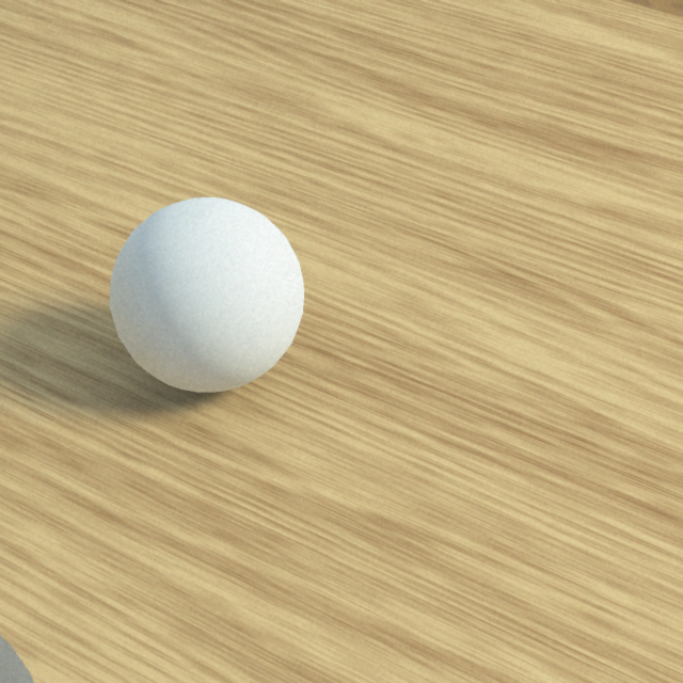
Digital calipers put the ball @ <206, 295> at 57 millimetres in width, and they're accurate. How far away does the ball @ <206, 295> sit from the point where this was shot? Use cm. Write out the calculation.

Real span ≈ 5.7 cm (from the question)
Opposite edges: (110, 295), (303, 295)
Apparent span = 303 − 110 = 193 px
Focal length ≈ 1550 px
Depth = focal length × real span ÷ apparent span = 1550 × 5.7 ÷ 193 = 45.8 cm
